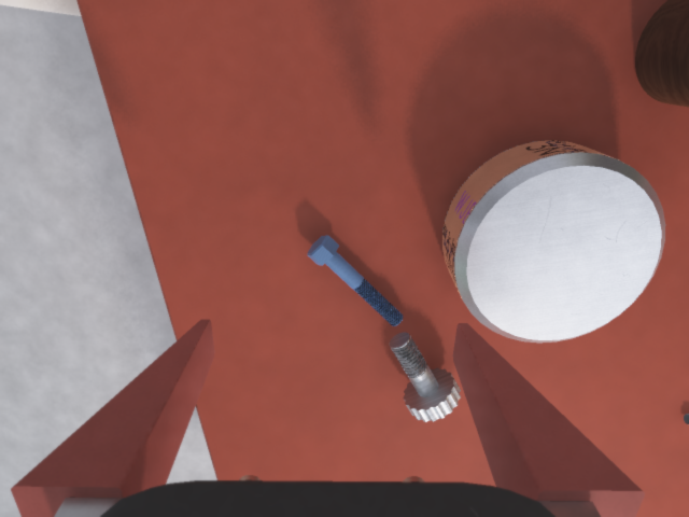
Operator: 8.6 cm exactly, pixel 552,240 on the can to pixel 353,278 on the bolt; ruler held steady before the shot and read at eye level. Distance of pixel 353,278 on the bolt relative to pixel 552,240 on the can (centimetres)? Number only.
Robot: 8.6
